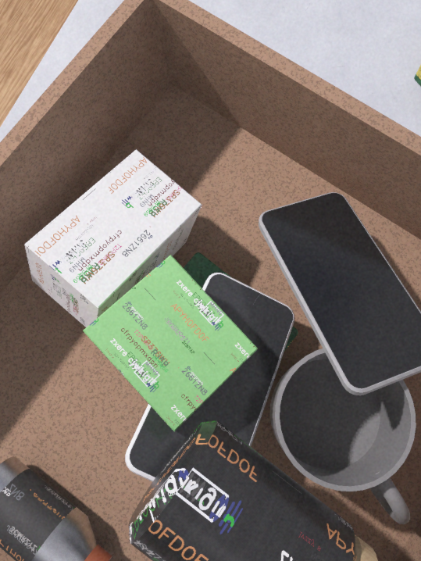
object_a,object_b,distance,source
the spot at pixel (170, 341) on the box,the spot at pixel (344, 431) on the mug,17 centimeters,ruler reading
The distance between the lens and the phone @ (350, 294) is 36 centimeters.
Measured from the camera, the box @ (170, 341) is 34 centimeters away.
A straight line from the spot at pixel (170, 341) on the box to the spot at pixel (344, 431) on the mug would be 17 centimeters long.
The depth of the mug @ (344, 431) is 42 centimeters.
